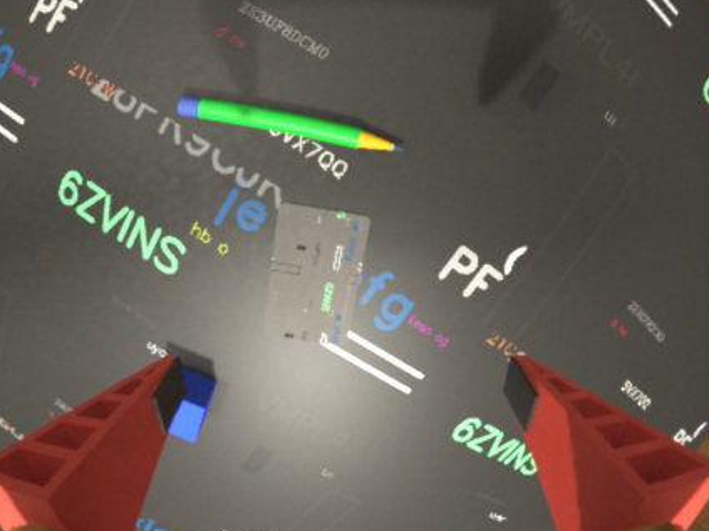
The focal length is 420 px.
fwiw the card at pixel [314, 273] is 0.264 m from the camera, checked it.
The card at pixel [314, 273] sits 0.264 m from the camera.
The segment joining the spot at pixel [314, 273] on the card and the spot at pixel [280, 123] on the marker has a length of 0.095 m.
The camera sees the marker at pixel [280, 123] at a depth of 0.225 m.
